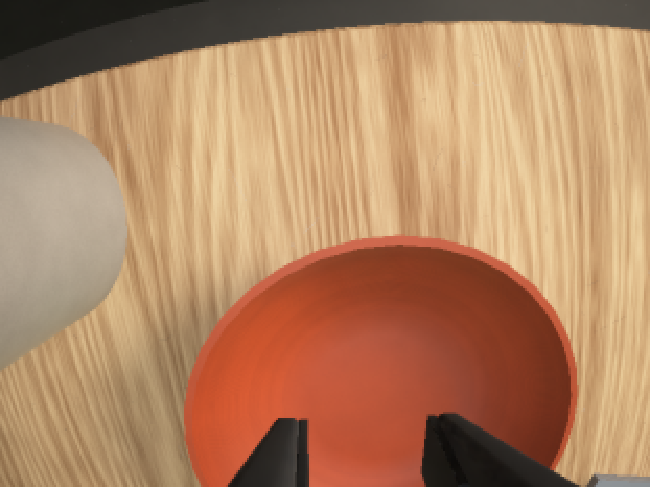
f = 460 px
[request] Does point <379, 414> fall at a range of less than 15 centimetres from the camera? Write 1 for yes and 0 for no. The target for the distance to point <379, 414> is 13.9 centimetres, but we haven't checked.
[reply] 0
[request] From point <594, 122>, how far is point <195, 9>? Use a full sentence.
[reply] The vector from point <594, 122> to point <195, 9> has a length of 93 centimetres.
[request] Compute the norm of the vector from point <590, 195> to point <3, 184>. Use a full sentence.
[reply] Measured point to point, point <590, 195> and point <3, 184> are 21.4 centimetres apart.
